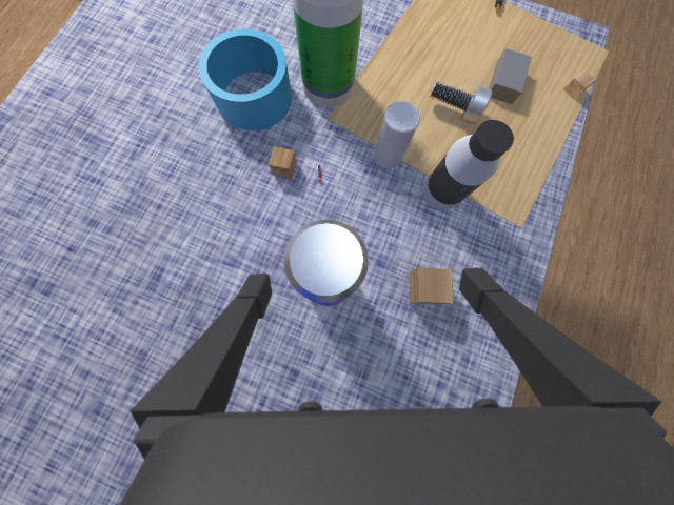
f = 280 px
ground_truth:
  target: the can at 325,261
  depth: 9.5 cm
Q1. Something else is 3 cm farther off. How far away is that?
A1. 12.5 cm

